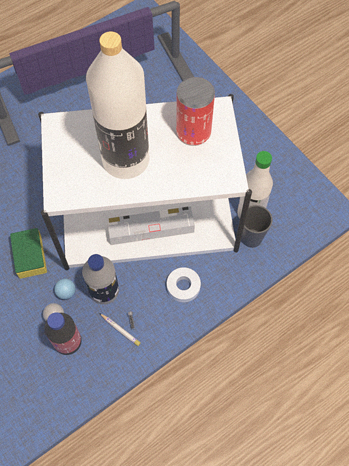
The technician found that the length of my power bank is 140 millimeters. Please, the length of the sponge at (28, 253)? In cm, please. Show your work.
Depth ≈ 132.8 cm
Edge pixels: (24, 231), (31, 275)
Size in pixels = √((31 − 24)² + (275 − 231)²) = 45 px
Focal length ≈ 620 px
True size = depth × size in pixels ÷ focal length = 132.8 × 45 ÷ 620 = 9.6 cm
